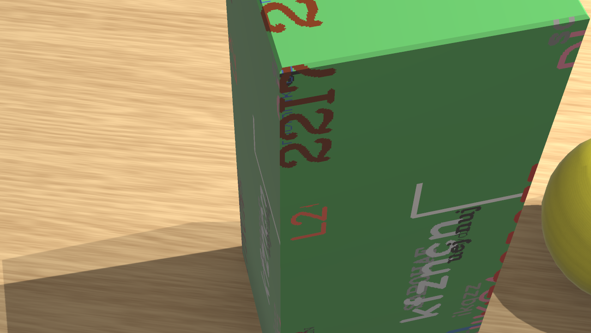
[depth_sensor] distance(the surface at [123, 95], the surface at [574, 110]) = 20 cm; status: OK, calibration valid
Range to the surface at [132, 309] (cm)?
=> 37.2 cm
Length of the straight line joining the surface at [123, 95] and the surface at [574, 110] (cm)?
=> 20 cm
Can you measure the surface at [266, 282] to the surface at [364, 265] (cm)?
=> 4.6 cm
